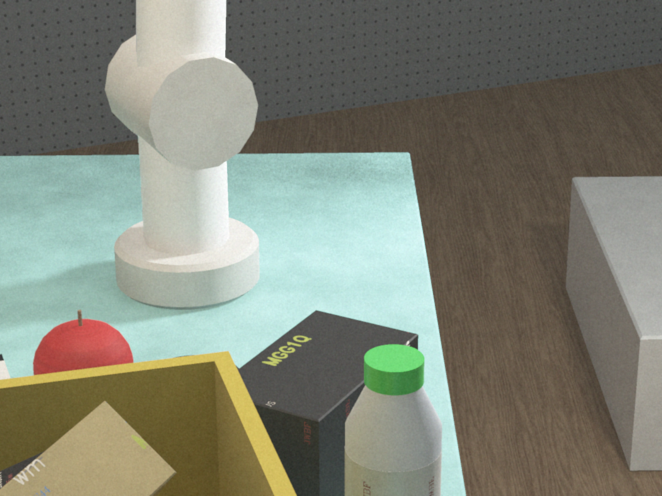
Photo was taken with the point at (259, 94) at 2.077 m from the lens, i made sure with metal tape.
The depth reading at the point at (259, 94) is 2.077 m.
